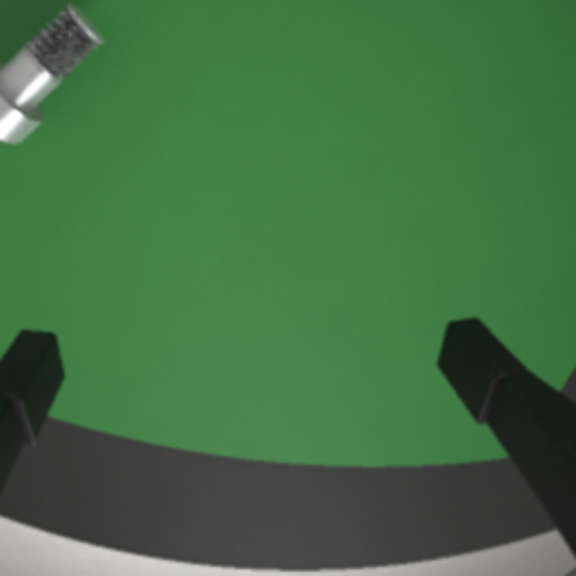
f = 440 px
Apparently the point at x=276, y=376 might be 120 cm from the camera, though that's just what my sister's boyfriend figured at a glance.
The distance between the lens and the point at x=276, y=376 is 18.1 cm.
